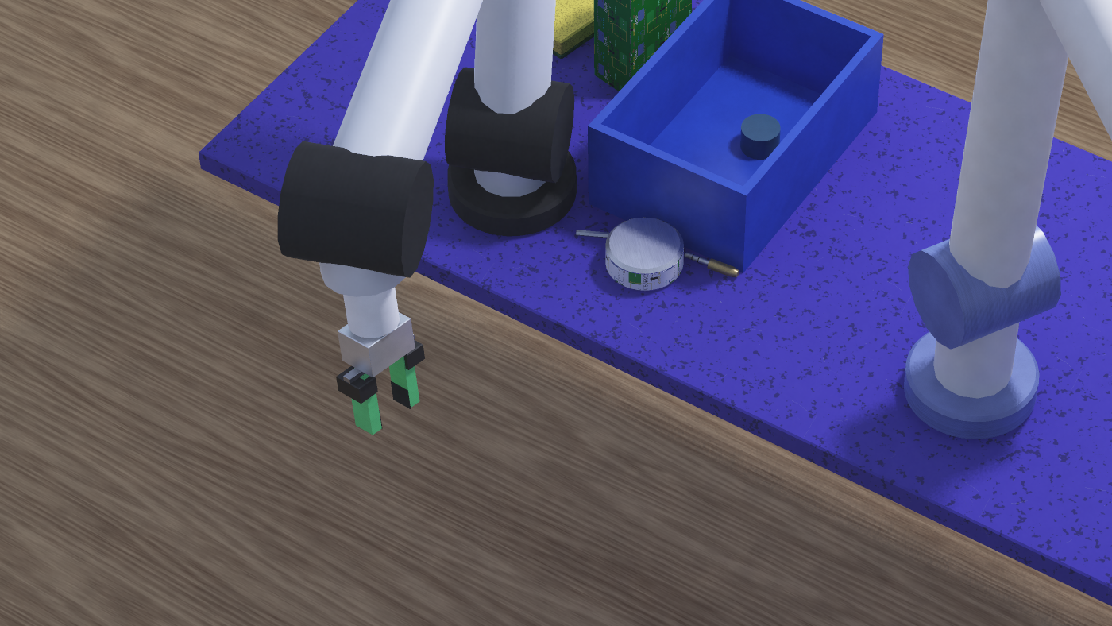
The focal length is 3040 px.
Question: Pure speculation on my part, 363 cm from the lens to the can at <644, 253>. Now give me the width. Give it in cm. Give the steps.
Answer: Depth ≈ 328.1 cm
Opposite edges: (605, 254), (683, 254)
Span in the image = 683 − 605 = 78 px
True span = depth × span in the image ÷ focal length = 328.1 × 78 ÷ 3040 = 8.4 cm
